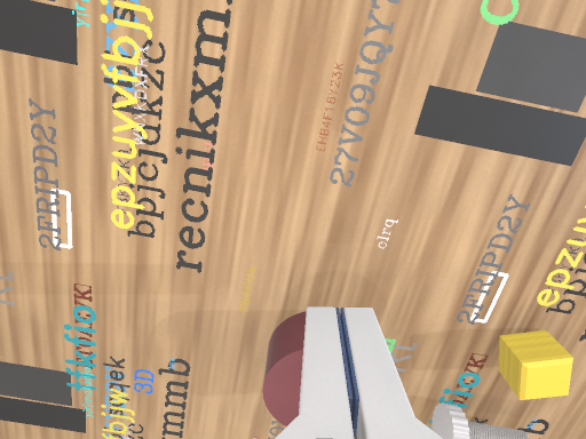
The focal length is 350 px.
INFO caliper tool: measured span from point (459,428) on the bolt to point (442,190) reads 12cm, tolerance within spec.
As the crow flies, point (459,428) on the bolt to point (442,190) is 12cm.
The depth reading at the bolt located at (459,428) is 17.3cm.
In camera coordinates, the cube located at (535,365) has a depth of 15.4cm.
